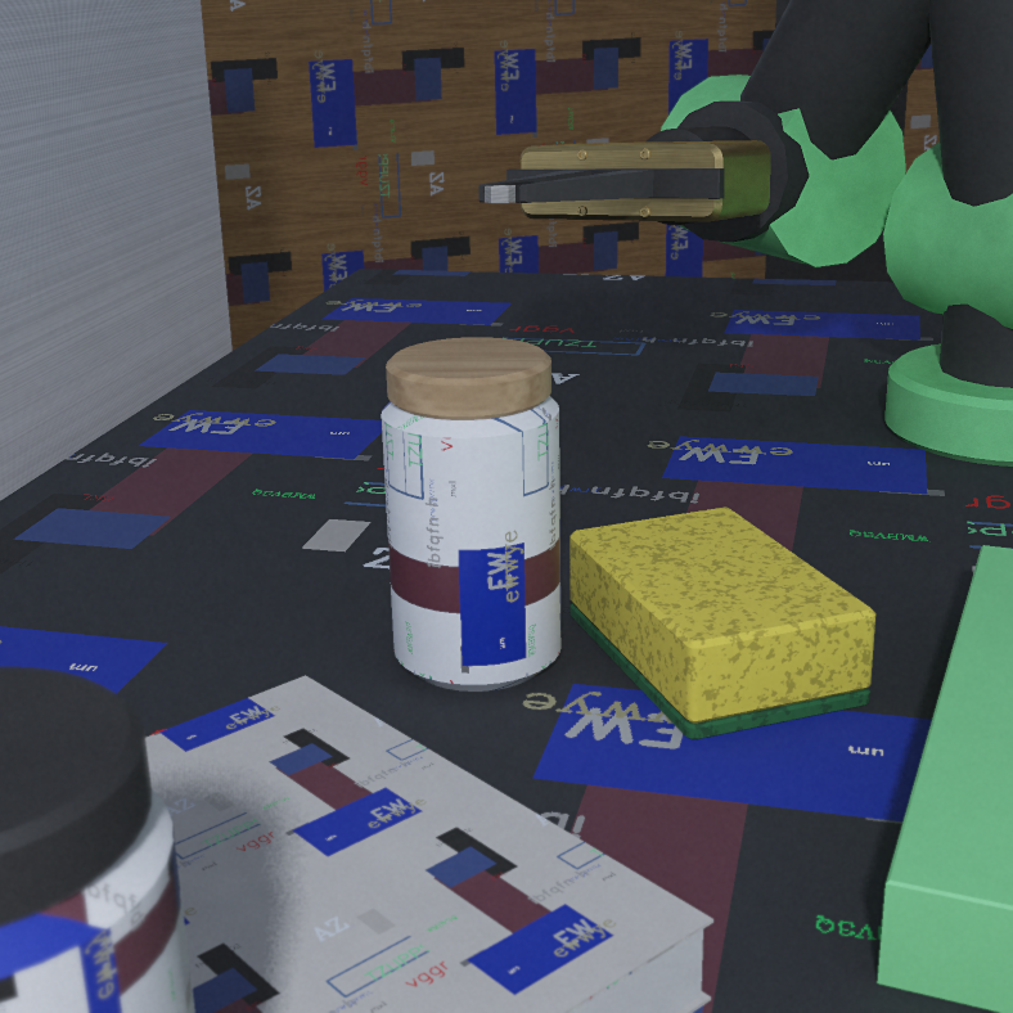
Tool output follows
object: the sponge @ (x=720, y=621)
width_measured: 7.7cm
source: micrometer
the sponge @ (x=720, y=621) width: 7.7cm.
